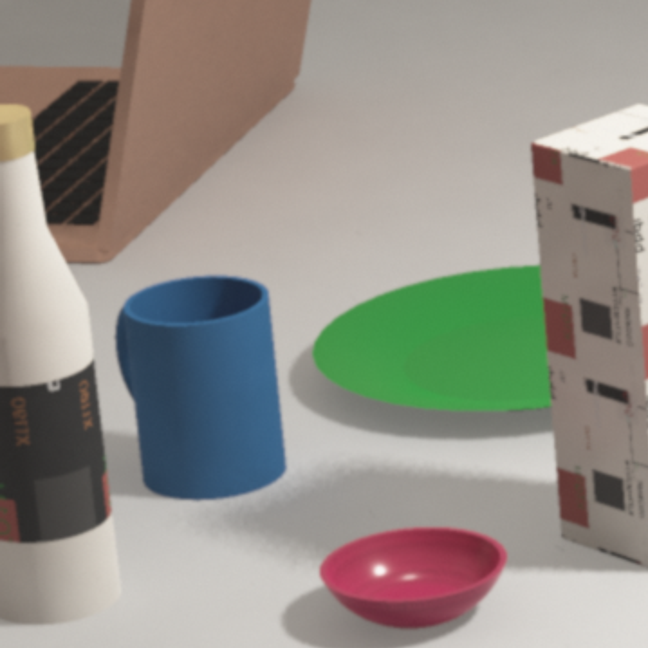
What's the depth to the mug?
215 centimeters.
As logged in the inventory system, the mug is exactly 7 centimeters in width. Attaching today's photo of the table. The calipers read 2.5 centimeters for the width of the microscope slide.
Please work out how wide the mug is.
7 centimeters.
